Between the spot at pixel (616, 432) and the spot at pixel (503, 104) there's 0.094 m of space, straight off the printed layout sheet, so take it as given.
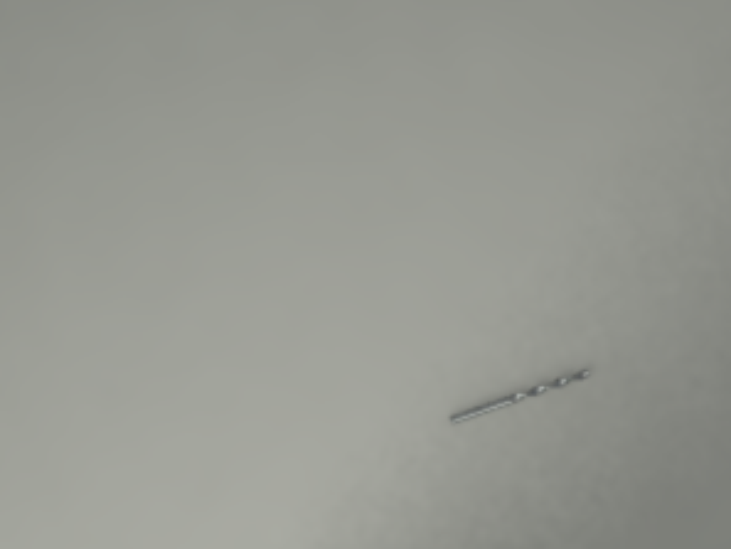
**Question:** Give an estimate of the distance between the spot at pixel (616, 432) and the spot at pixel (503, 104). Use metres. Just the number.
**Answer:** 0.094

